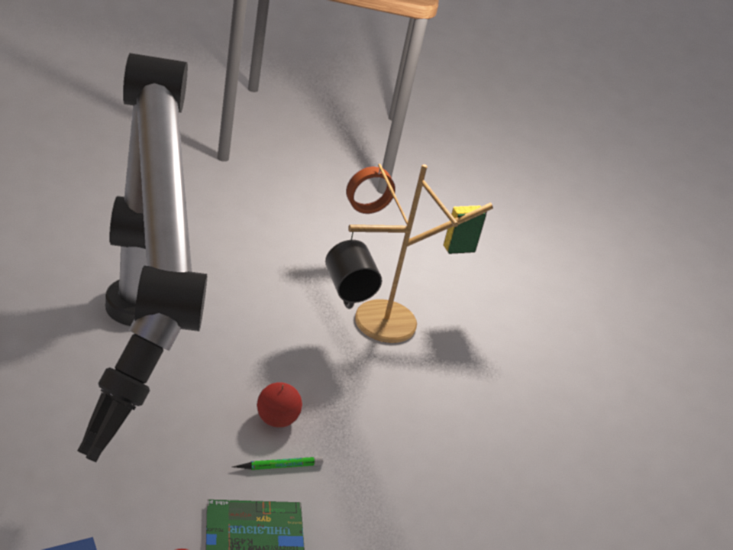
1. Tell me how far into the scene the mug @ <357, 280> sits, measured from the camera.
1.77 m
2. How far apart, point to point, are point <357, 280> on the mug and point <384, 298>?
0.2 m
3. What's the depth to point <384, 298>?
1.96 m
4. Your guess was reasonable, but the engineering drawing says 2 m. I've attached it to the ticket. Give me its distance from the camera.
2 m
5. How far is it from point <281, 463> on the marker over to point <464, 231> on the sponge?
0.57 m
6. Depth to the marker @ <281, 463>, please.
1.58 m
